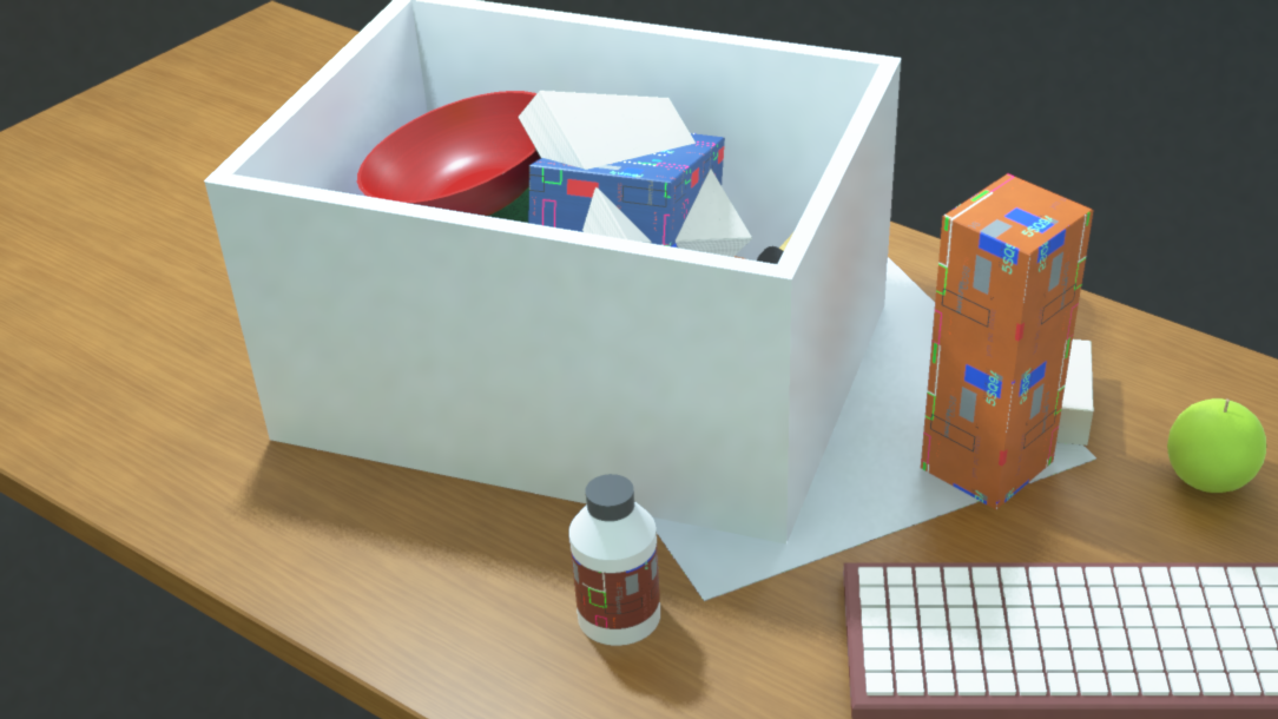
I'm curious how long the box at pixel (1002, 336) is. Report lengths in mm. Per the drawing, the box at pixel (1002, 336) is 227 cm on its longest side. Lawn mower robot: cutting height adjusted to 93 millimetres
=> I think there's been a mix-up: it looks like 227 millimetres, not 227 cm.
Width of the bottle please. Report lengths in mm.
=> 53 millimetres.
